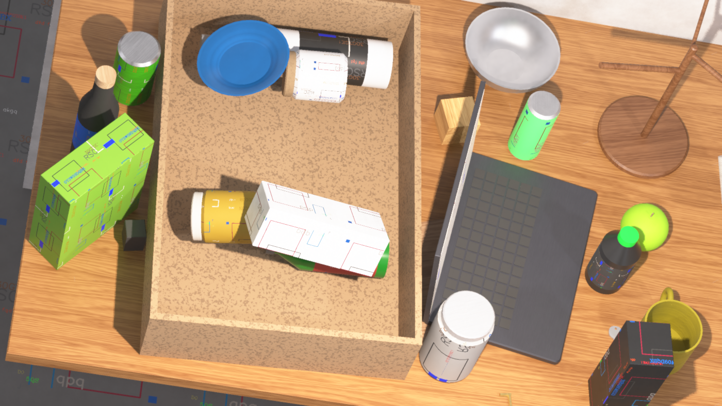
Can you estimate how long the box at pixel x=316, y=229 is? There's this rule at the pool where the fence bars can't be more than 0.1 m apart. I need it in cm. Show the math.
Distance ≈ 368.4 cm
Edge pixels: (247, 210), (385, 248)
Apparent size = √((385 - 247)² + (248 - 210)²) = 143 px
Focal length ≈ 2510 px
Real size = distance · apparent size / focal length = 368.4 · 143 / 2510 = 21.0 cm
